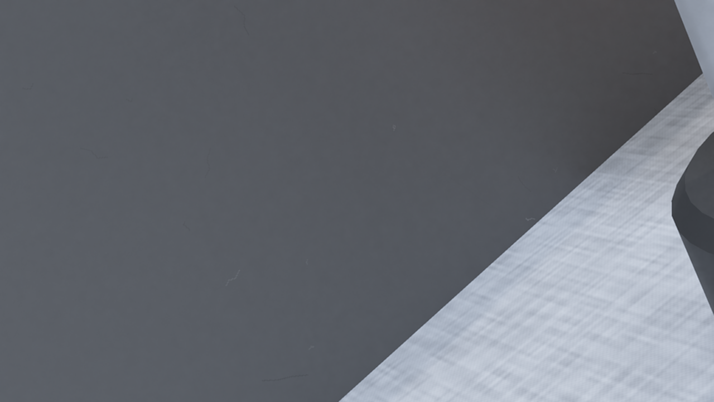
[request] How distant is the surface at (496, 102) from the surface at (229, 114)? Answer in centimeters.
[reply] 7.8 cm.
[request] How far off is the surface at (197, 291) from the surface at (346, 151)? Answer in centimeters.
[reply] 5 cm.
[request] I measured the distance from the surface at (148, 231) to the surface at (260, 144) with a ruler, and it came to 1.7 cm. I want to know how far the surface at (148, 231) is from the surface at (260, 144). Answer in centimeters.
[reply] 1.7 cm.
